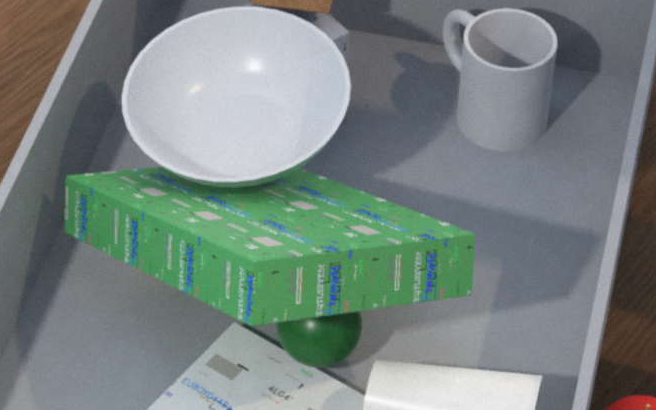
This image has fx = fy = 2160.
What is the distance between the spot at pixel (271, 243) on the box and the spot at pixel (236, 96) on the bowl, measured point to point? In the real scene, the spot at pixel (271, 243) on the box and the spot at pixel (236, 96) on the bowl are separated by 0.8ft, point to point.
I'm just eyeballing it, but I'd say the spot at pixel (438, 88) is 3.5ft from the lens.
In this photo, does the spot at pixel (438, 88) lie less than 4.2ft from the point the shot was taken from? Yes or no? No.
